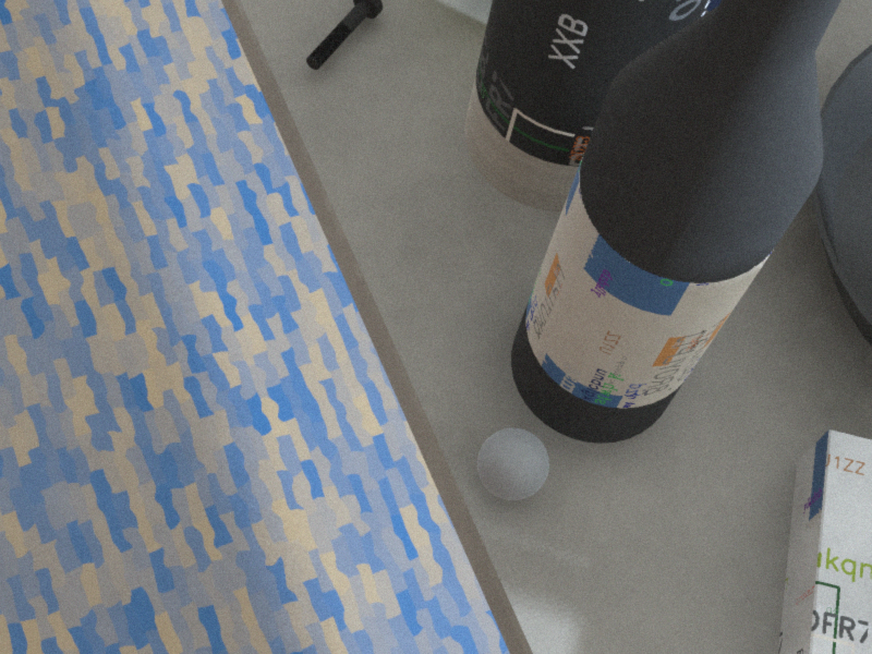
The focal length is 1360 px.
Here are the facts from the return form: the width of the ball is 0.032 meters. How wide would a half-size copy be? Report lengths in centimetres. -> 1.6 centimeters.
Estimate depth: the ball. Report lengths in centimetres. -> 61 centimeters.
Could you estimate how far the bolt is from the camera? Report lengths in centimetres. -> 73.2 centimeters.
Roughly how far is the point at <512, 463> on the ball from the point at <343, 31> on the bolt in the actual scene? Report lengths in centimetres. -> 26.6 centimeters.
